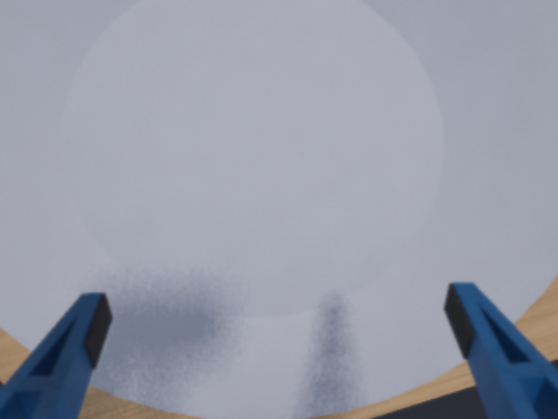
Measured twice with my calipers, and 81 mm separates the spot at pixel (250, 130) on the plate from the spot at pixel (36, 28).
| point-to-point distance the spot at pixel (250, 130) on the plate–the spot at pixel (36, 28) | 81 mm |
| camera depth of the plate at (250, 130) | 195 mm |
